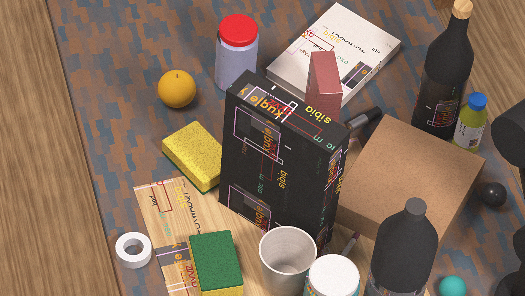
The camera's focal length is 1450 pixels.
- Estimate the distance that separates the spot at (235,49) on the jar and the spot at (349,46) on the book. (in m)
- 0.25 metres
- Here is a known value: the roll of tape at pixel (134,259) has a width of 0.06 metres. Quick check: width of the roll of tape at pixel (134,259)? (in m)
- 0.06 metres
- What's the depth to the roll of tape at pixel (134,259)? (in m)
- 2.44 metres
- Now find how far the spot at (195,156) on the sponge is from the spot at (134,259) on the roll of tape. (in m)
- 0.23 metres
